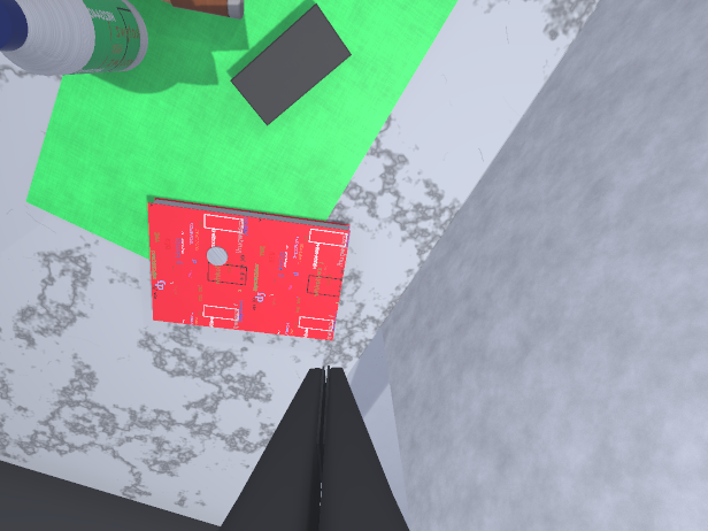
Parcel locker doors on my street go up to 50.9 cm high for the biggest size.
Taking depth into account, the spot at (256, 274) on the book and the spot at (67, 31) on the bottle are 23.3 cm apart.
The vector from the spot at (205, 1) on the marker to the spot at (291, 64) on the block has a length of 7.5 cm.
